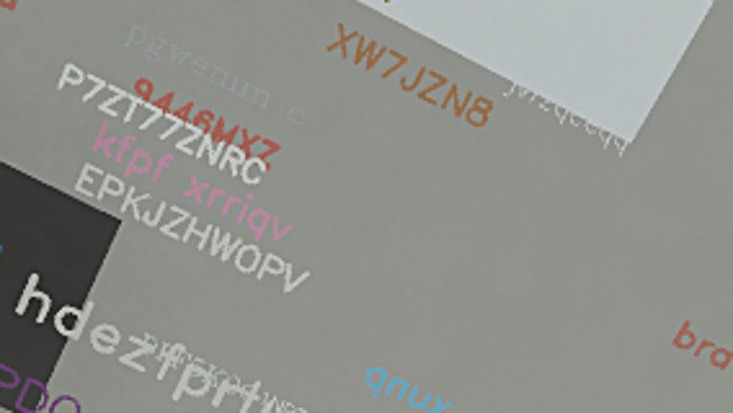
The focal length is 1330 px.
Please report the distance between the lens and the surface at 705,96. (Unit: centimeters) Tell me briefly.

It's 13.6 centimetres away.

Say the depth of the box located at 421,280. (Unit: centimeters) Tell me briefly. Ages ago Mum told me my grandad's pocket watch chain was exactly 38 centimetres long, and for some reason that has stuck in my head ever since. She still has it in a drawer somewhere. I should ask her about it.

Approximately 14.4 centimetres.

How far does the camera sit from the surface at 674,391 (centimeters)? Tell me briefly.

The depth is 14.5 centimetres.

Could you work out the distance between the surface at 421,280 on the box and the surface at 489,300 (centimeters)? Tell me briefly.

I'd say 0.8 centimetres.

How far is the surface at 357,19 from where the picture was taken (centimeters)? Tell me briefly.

It's about 13.6 centimetres away.

